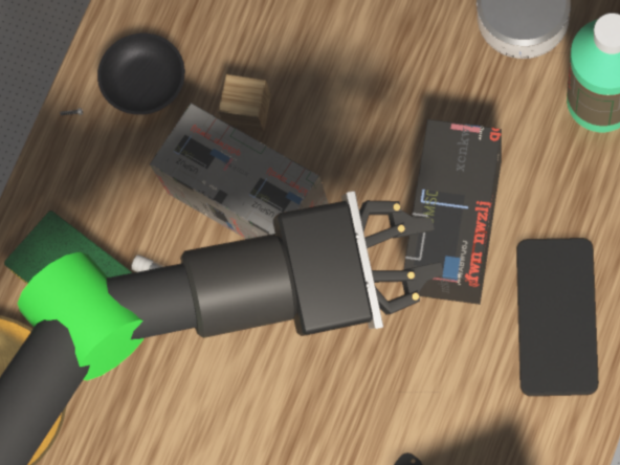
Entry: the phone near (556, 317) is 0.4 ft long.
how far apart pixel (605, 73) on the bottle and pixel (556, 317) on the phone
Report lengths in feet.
0.6 ft
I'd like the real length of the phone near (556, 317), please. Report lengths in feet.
0.4 ft
